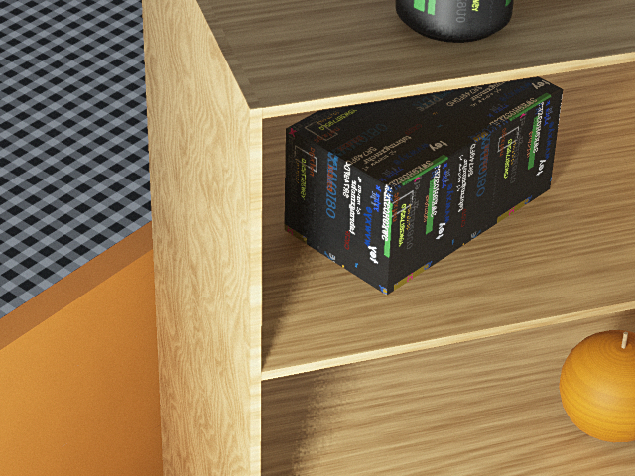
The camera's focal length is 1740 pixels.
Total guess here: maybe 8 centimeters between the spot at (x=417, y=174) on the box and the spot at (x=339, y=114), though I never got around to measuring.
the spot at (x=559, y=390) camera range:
104 centimeters
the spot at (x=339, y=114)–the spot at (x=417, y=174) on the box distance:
6 centimeters
